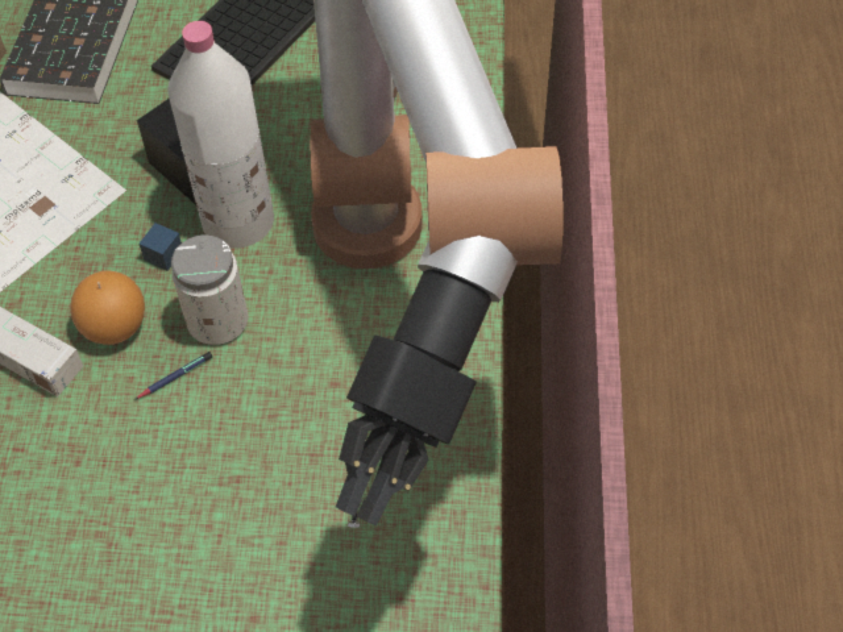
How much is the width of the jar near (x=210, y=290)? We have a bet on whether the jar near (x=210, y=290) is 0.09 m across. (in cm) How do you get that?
Distance ≈ 142.6 cm
Edges: (178, 297), (240, 282)
Apparent size = √((240 - 178)² + (297 - 282)²) = 64 px
Focal length ≈ 1320 px
True size = distance × apparent size / focal length = 142.6 × 64 / 1320 = 6.9 cm
